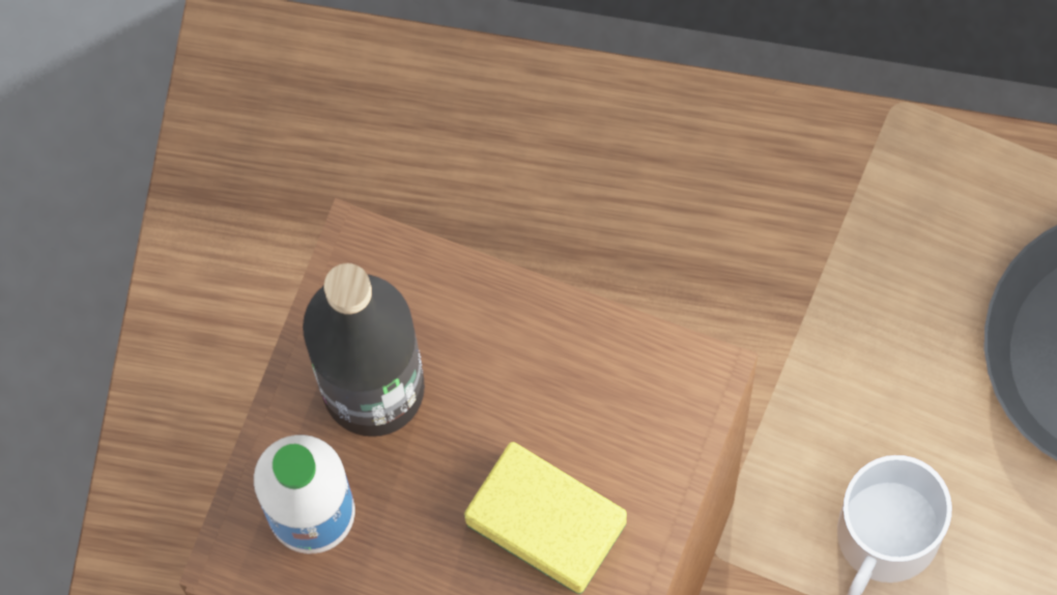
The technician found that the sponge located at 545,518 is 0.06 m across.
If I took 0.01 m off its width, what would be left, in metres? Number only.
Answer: 0.05
